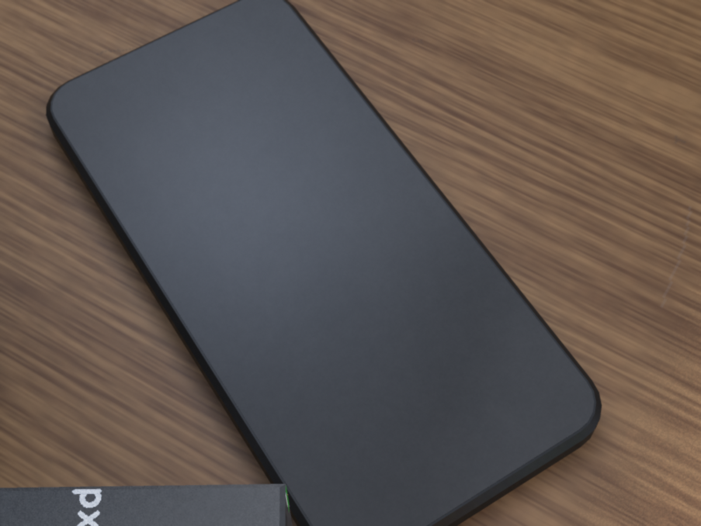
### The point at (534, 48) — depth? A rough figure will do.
Its depth is about 33 centimeters.

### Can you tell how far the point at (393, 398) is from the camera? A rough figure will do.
Maybe 27 centimeters.

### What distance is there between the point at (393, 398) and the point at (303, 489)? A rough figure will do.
~3 centimeters

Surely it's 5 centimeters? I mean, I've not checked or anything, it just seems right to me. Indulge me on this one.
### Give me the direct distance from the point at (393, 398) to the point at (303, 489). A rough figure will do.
The distance is about 3 centimeters.

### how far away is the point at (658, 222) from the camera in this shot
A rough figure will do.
Its depth is about 31 centimeters.

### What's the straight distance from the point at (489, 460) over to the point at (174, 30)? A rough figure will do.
About 15 centimeters apart.

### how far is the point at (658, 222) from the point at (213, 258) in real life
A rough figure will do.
approx 11 centimeters

